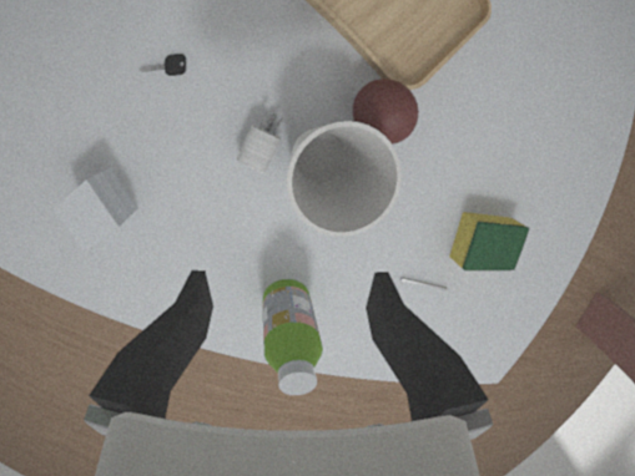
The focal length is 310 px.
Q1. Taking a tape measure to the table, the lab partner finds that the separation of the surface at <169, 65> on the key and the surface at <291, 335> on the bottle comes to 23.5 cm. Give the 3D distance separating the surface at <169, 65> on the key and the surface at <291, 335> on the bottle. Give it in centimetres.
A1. 23.5 cm.

